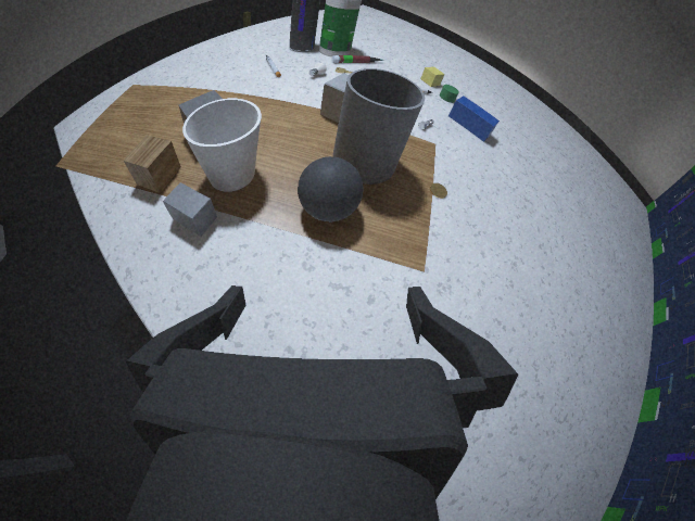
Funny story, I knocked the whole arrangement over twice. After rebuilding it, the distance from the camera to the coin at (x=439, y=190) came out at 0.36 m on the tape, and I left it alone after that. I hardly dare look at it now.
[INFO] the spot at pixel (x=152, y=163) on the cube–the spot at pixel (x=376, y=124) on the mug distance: 0.244 m
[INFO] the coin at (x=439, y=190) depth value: 0.36 m
